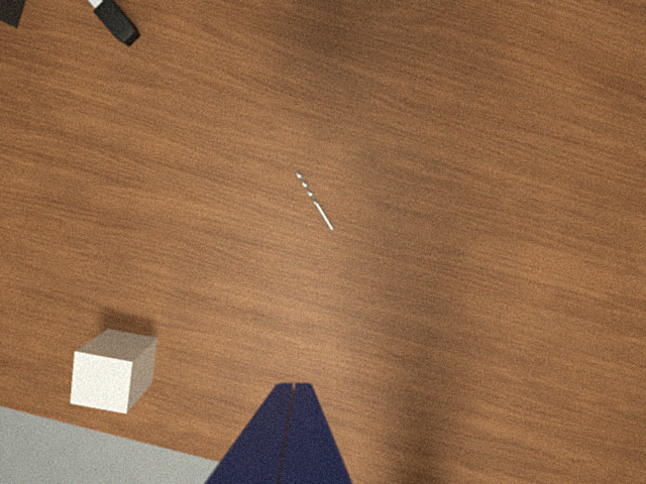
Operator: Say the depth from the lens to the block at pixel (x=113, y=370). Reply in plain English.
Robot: In camera coordinates, the block at pixel (x=113, y=370) has a depth of 31.2 centimeters.
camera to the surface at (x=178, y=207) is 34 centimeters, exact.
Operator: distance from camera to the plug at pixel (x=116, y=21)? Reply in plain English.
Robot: Seen from the camera, the plug at pixel (x=116, y=21) lies at a depth of 30.3 centimeters.
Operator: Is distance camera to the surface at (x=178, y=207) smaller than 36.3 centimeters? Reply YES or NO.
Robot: YES.
